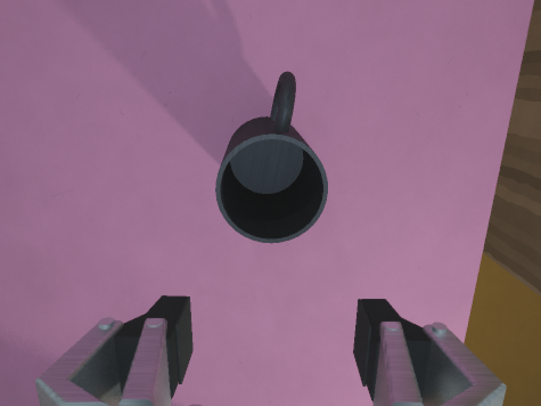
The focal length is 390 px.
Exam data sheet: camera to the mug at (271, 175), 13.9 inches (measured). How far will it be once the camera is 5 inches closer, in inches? 8.9 inches
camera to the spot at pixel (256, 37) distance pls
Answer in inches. approx. 12.7 inches
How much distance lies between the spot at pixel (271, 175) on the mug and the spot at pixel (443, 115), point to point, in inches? approx. 6.3 inches
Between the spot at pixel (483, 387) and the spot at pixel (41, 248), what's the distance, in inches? approx. 15 inches
